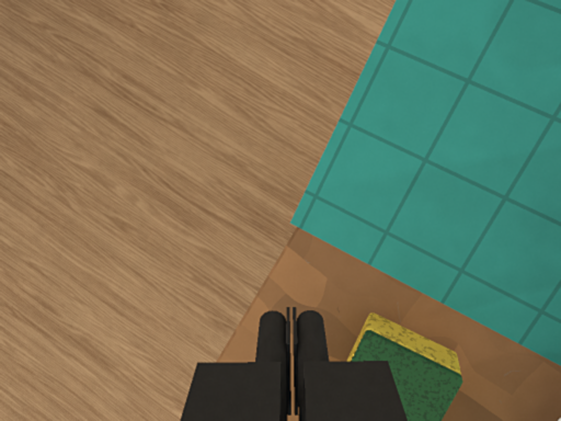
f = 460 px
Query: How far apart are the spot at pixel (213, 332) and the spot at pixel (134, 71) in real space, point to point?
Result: 73.6 centimeters
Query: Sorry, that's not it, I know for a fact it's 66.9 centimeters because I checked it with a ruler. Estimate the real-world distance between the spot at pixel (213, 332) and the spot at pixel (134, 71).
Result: 66.9 centimeters
